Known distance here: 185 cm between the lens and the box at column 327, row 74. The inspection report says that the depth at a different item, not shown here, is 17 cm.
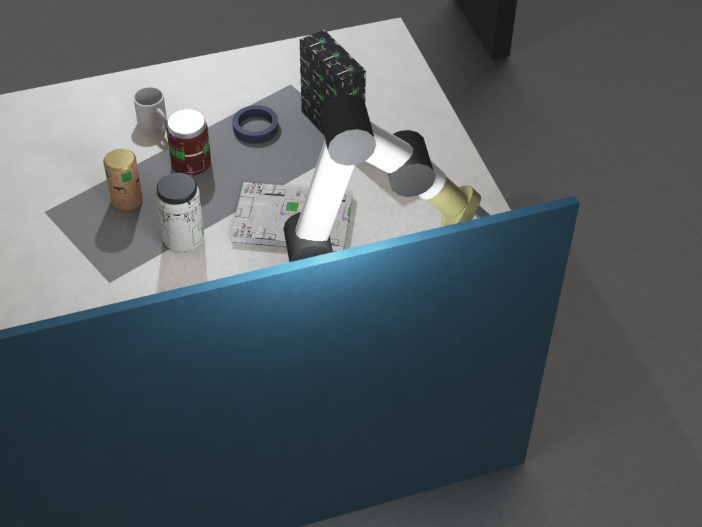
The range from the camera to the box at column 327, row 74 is 185 cm.
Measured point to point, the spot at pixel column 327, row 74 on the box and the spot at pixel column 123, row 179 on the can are 35 cm apart.
